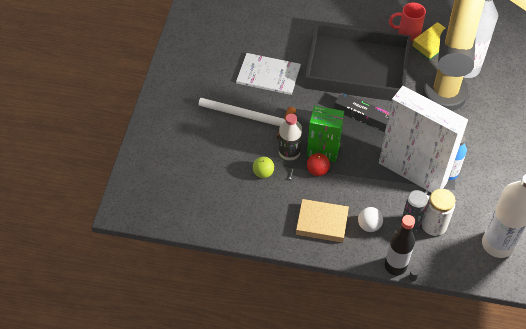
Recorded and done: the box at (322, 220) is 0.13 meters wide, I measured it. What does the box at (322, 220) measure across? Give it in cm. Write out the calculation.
Actual size ≈ 13.0 cm (from the question)
There's nothing to calculate: the width is 13.0 cm.
